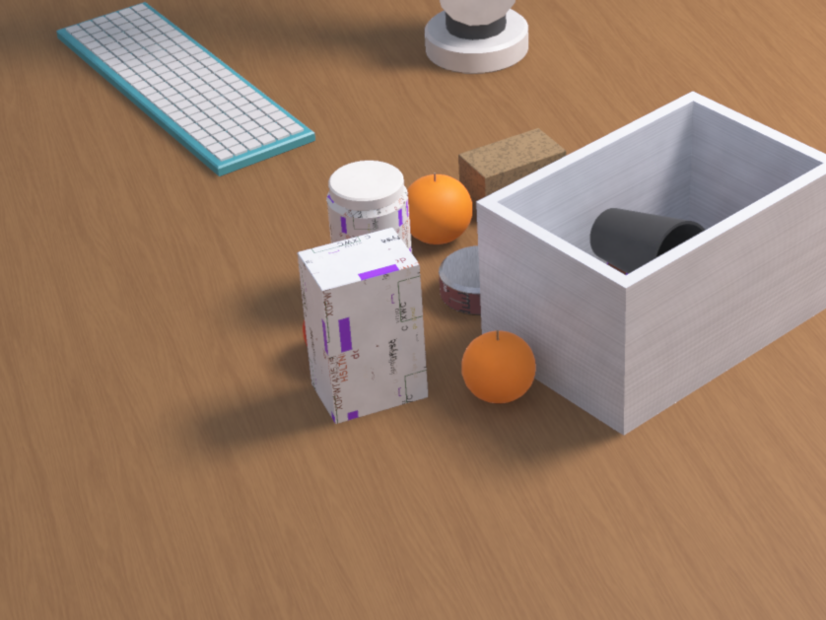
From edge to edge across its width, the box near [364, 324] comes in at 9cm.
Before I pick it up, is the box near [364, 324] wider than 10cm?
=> no
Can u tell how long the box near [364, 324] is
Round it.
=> The longest visible dimension of the box near [364, 324] is 14cm.
